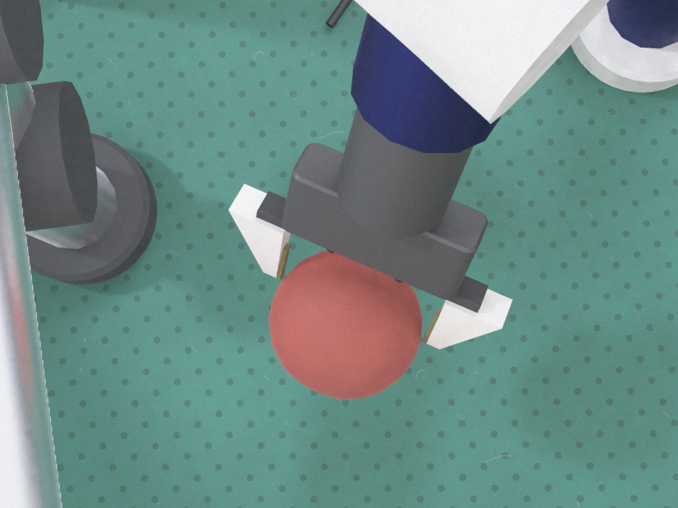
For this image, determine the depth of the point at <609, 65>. about 737 millimeters
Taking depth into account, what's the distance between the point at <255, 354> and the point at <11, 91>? about 283 millimeters
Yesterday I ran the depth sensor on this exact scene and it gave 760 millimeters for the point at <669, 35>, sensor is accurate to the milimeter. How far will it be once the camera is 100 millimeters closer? 660 millimeters
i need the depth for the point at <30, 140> about 592 millimeters
